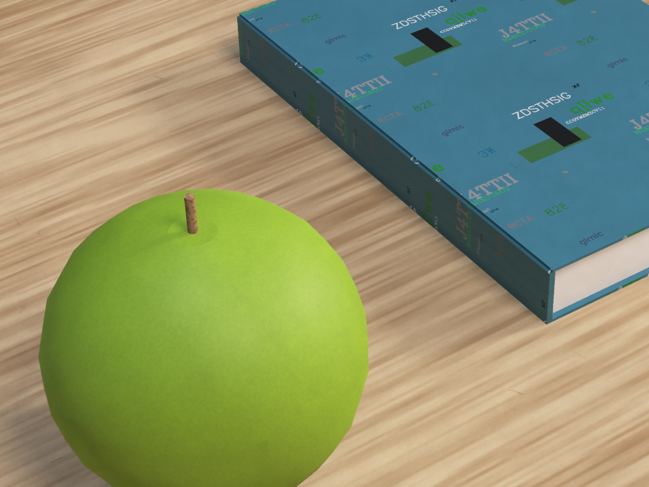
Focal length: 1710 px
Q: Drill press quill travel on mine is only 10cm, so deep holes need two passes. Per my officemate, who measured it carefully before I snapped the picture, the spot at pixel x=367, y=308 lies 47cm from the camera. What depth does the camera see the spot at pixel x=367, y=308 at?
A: 47cm
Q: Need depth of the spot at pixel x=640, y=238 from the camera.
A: 46.9cm
